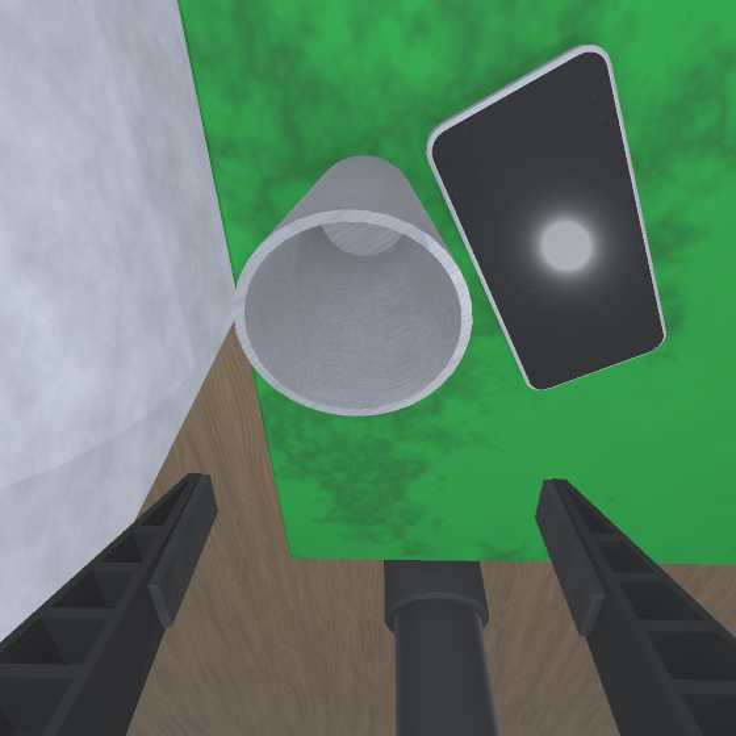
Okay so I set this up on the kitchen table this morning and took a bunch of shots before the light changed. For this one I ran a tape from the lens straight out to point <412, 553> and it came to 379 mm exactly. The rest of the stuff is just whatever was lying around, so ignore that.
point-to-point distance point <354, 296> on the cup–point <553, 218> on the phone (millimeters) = 95
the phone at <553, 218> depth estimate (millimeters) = 208
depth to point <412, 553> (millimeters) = 379
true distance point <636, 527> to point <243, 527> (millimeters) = 1597
